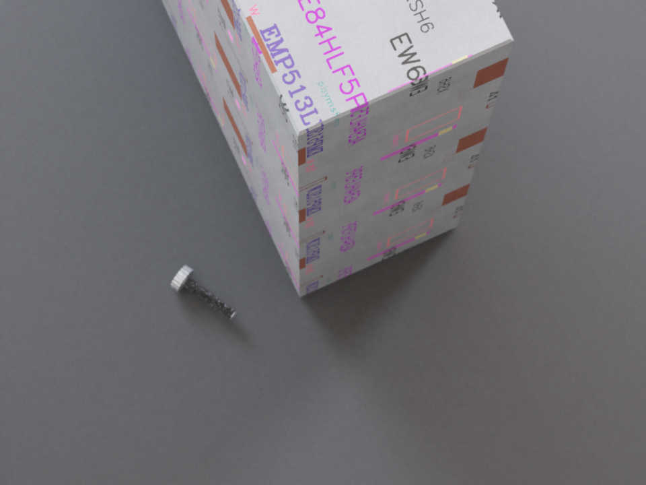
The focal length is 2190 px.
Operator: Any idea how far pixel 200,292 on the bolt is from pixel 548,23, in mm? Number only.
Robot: 164
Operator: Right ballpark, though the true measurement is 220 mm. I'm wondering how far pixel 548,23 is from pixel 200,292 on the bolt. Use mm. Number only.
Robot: 220
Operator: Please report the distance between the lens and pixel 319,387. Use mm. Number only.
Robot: 1053
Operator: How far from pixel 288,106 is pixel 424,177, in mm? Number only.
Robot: 167
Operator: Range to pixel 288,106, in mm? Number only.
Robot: 772
